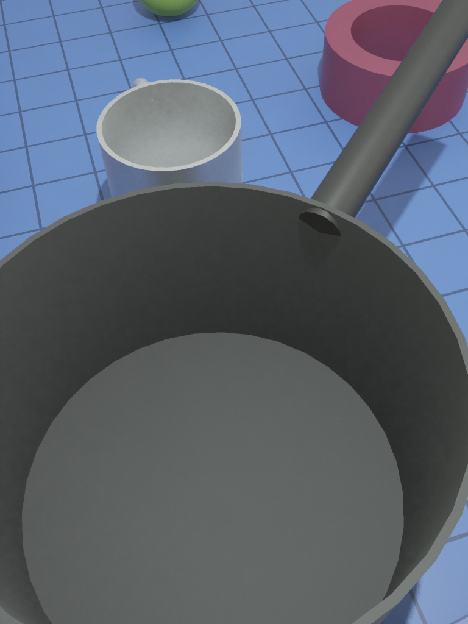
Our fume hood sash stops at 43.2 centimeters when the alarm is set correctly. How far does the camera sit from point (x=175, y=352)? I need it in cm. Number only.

37.6

